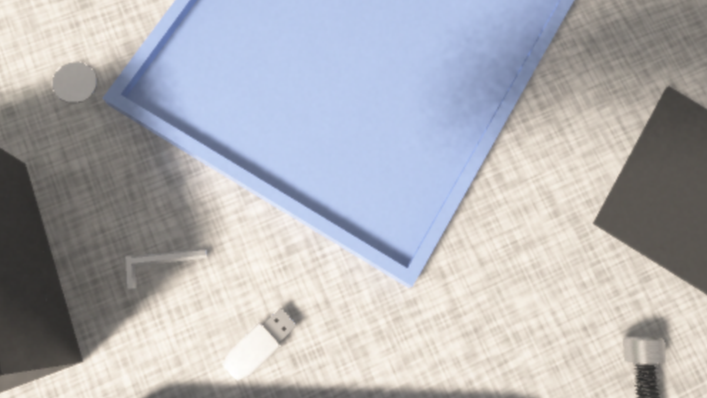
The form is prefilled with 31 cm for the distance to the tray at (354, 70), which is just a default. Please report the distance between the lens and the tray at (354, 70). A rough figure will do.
34 cm

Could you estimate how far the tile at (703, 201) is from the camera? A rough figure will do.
35 cm

